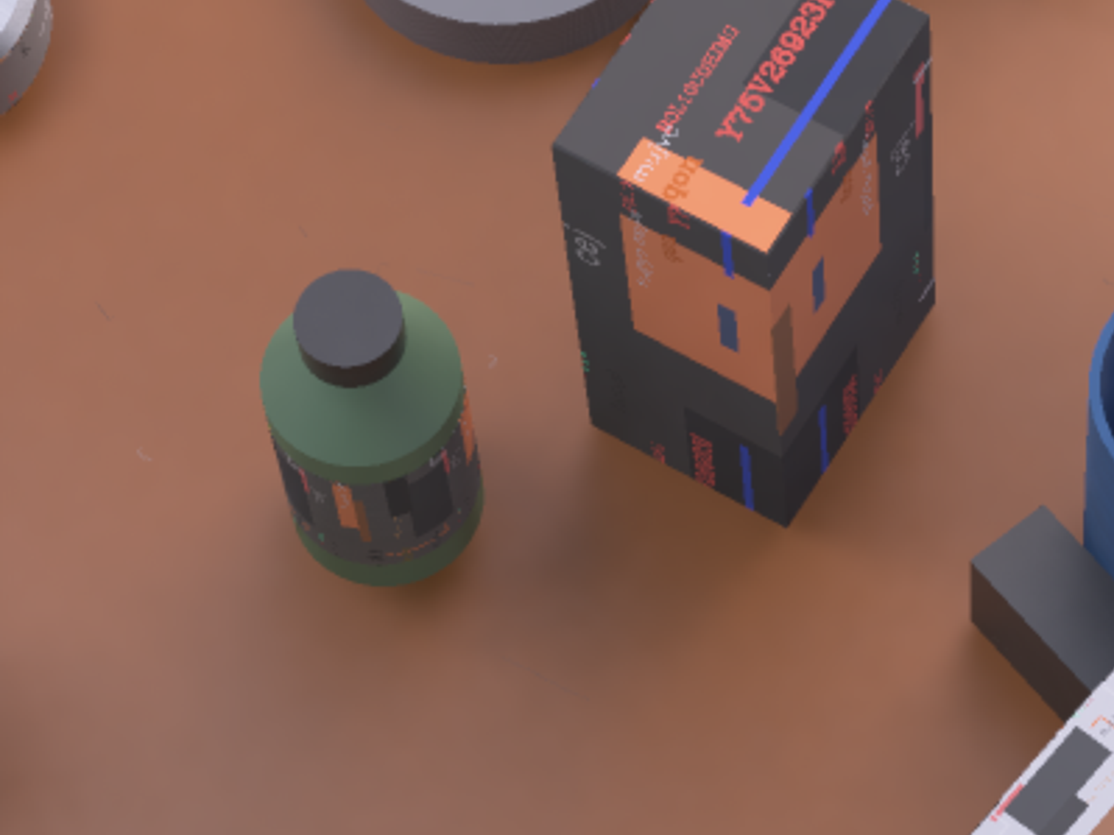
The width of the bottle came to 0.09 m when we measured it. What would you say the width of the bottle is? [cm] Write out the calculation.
Actual span ≈ 9.0 cm, as given
So the width is 9.0 cm.
